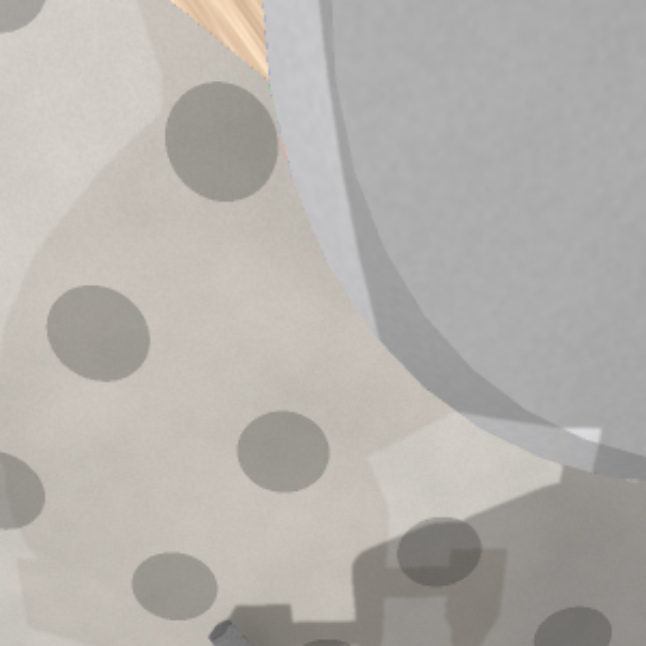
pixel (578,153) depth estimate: 44 mm
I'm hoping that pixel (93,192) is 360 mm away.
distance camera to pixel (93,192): 167 mm
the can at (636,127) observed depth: 44 mm
